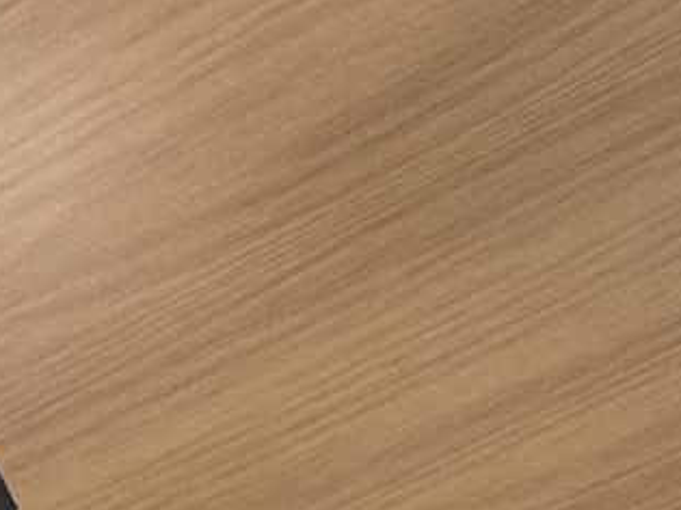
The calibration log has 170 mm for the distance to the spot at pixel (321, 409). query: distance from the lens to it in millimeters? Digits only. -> 170
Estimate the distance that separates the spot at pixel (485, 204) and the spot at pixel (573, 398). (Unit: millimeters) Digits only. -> 44
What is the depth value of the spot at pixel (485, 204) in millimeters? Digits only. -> 152
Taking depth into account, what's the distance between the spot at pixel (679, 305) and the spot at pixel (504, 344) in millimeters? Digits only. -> 33
